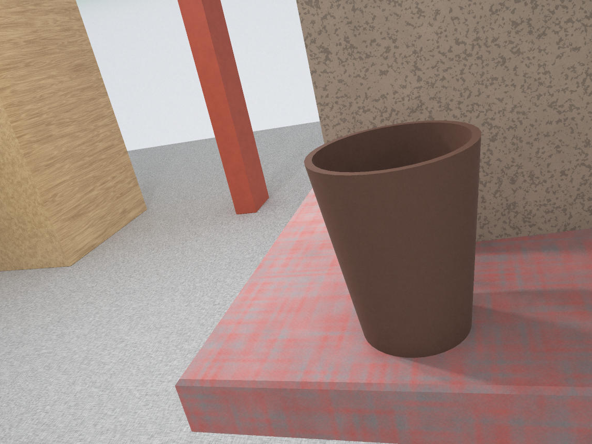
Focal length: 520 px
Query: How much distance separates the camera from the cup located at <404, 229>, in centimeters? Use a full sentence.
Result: The camera sees the cup located at <404, 229> at a depth of 17.4 centimetres.
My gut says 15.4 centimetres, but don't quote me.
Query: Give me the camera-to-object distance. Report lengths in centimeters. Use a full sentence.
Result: Measured from the camera, the cup located at <404, 229> is 17.4 centimetres away.
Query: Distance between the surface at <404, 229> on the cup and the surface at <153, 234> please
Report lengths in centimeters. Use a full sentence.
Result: The surface at <404, 229> on the cup and the surface at <153, 234> are 296.3 centimetres apart.
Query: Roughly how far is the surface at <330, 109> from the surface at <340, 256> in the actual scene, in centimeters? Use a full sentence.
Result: The vector from the surface at <330, 109> to the surface at <340, 256> has a length of 9.6 centimetres.
